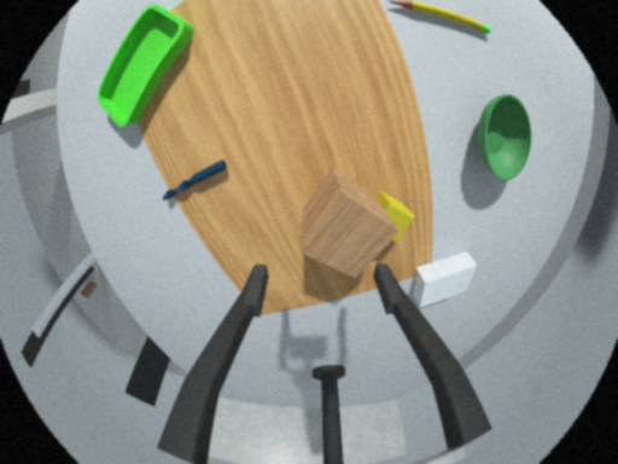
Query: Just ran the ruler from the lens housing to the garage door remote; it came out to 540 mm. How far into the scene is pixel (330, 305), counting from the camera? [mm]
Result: 292 mm
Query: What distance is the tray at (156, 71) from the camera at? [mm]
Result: 108 mm
